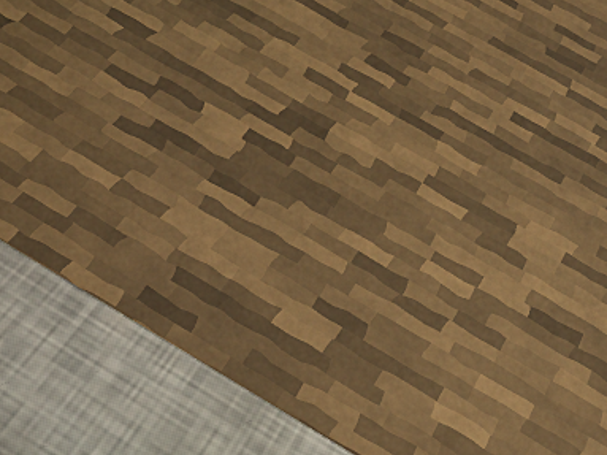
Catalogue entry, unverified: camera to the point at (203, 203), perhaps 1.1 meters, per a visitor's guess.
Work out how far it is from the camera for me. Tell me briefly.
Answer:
The point at (203, 203) sits about 1.291 meters away.
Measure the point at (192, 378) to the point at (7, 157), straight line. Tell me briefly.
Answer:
approx 0.936 meters
